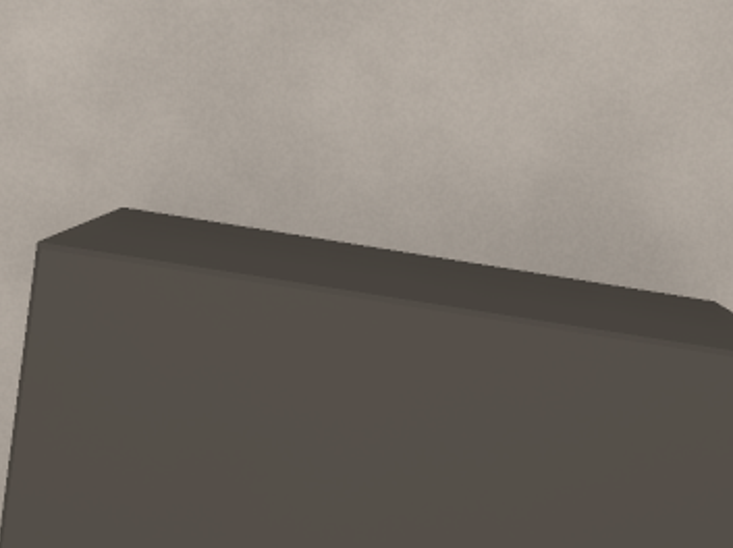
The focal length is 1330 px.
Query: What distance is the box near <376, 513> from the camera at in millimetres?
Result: ~195 mm
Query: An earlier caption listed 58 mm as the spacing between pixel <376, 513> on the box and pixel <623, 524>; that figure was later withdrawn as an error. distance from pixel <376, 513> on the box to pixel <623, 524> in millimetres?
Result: ~37 mm
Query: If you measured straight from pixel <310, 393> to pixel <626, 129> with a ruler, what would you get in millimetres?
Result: ~93 mm
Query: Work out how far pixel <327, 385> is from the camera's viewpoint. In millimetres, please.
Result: ~193 mm
